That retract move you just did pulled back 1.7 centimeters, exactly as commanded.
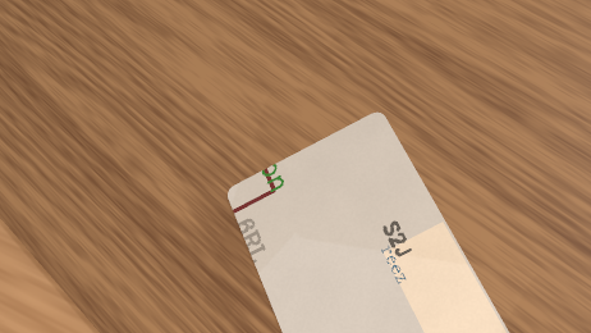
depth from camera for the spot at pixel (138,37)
25.2 centimeters.
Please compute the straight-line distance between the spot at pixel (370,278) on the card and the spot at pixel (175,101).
9.2 centimeters.
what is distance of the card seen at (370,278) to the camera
18.9 centimeters.
